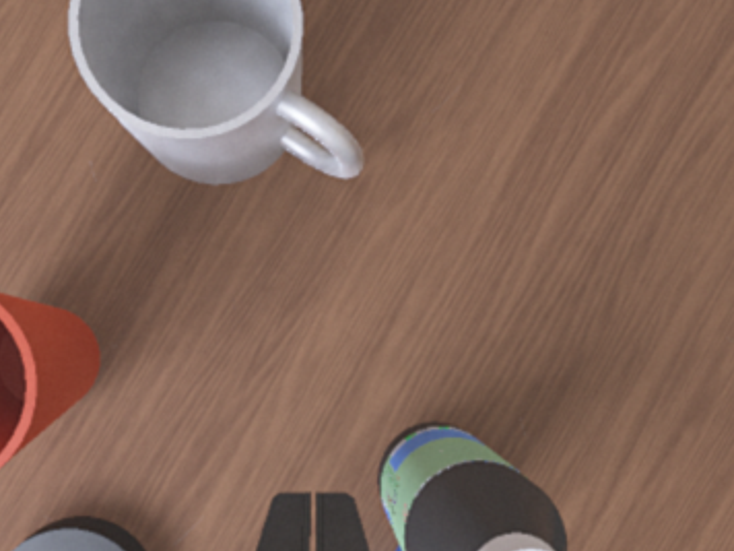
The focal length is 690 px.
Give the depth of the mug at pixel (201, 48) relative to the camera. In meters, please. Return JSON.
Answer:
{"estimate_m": 0.323}
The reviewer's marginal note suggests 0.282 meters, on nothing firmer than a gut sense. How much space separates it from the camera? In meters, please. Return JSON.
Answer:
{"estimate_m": 0.323}
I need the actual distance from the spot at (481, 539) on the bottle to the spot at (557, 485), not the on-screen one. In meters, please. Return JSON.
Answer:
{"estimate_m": 0.138}
